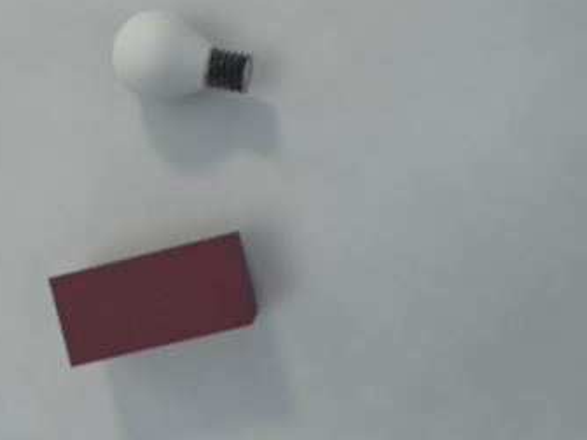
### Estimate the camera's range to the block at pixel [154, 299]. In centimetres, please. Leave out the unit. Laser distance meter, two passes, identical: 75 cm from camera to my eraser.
21.2

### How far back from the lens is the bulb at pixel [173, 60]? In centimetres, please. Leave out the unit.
21.4

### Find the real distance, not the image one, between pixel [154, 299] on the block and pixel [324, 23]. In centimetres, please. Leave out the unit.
11.2

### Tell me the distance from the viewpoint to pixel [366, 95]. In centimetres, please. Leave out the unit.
24

